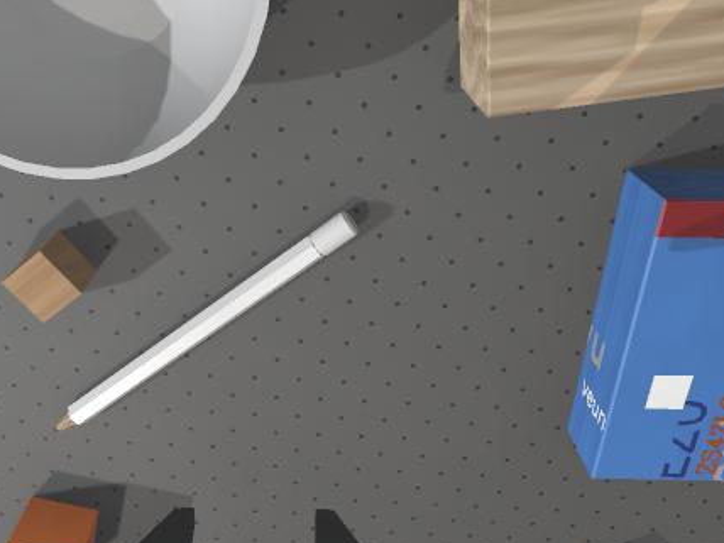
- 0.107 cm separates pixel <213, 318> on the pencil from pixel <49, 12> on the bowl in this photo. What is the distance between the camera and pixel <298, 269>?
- about 0.242m
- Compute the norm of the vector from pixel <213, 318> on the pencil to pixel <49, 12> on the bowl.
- 0.107 cm can't be right. It looks like about 0.107m.
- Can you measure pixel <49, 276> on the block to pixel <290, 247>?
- about 0.08m
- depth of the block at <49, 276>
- about 0.228m
